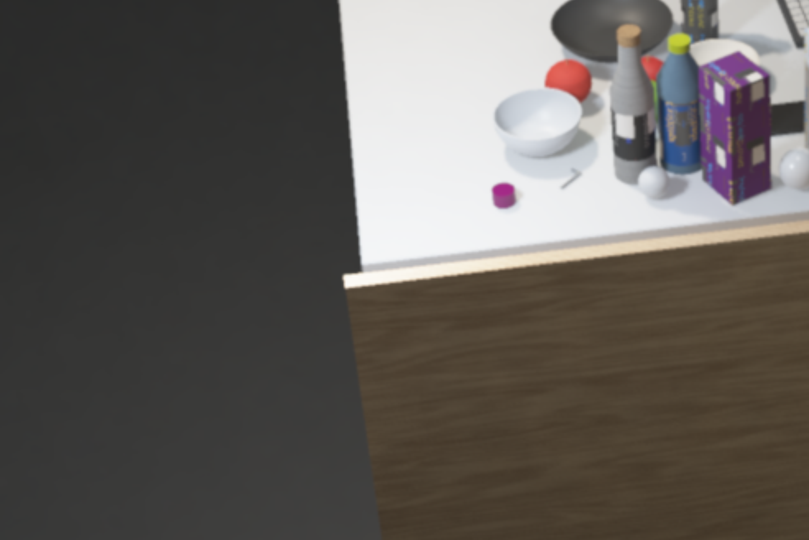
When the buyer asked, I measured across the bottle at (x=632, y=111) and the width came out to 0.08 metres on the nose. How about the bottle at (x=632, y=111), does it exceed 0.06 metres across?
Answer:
Yes
